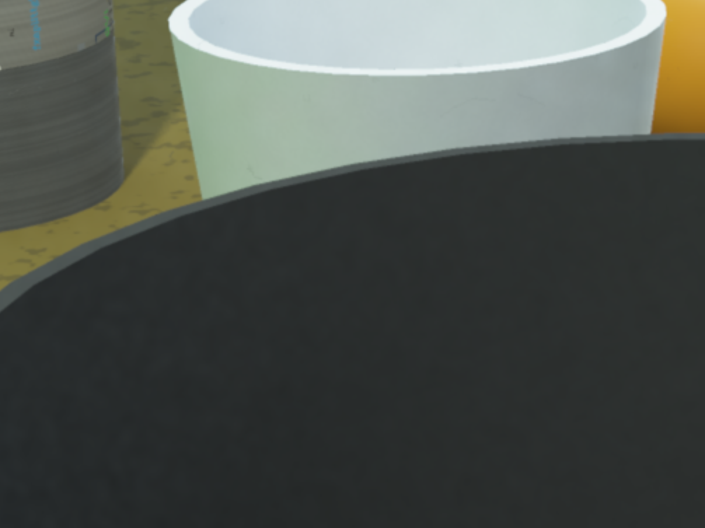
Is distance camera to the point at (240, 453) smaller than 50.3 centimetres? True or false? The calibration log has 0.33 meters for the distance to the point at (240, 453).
true
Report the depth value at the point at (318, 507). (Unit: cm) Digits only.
34.1
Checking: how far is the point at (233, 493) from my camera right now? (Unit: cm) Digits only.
33.1
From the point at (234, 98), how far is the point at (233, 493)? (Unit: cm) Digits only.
7.8
